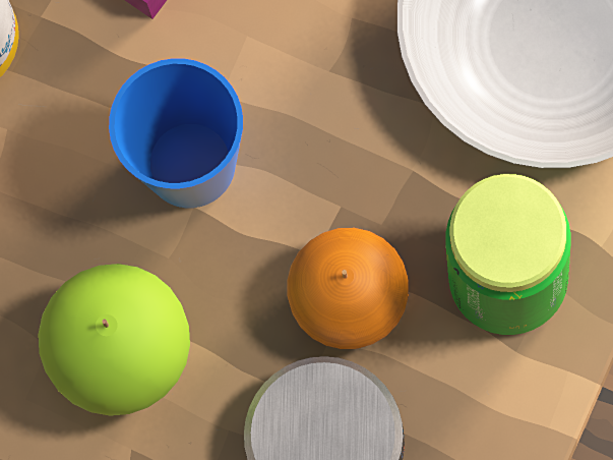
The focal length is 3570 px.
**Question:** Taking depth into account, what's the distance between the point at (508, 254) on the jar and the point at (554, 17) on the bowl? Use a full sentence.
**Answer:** In the real scene, the point at (508, 254) on the jar and the point at (554, 17) on the bowl are separated by 0.2 metres, point to point.

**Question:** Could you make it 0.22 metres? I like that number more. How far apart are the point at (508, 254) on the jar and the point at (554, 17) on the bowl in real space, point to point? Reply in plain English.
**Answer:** Straight-line distance, the point at (508, 254) on the jar to the point at (554, 17) on the bowl: 0.2 metres.

